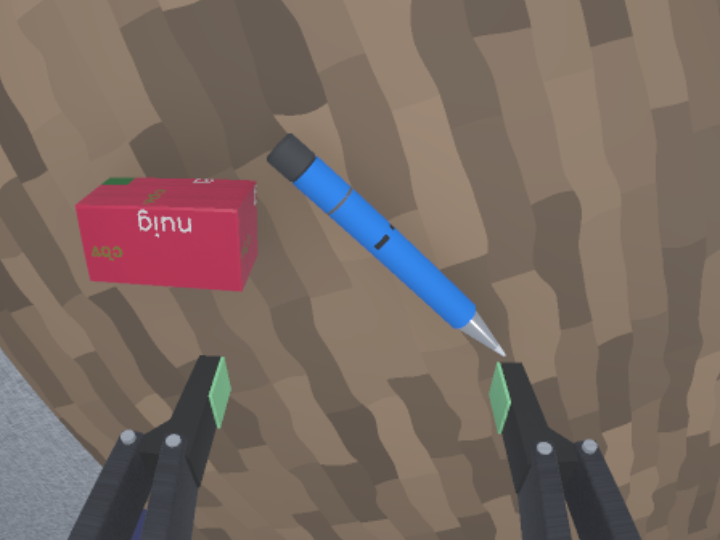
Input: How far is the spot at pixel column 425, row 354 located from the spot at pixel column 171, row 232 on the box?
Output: 12.2 cm
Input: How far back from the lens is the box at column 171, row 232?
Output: 16.2 cm
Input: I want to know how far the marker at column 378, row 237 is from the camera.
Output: 18 cm
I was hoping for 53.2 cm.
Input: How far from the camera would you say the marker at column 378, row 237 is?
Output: 18 cm
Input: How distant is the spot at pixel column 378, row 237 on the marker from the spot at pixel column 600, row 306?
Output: 10.8 cm
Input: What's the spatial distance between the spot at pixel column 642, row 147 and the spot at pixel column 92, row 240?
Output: 20.9 cm
